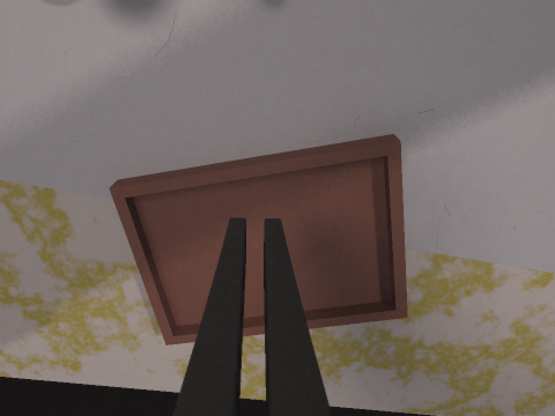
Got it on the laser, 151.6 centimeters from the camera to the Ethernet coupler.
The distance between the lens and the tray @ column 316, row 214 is 20.4 centimeters.
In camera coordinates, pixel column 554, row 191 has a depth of 20.3 centimeters.
